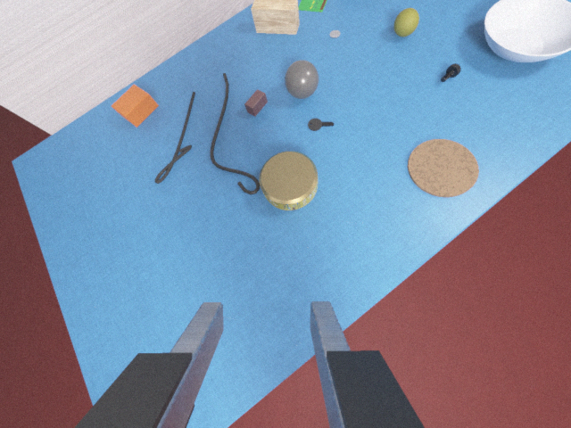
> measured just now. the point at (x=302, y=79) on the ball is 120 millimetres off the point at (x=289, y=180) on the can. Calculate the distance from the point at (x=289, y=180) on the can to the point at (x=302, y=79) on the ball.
120 millimetres
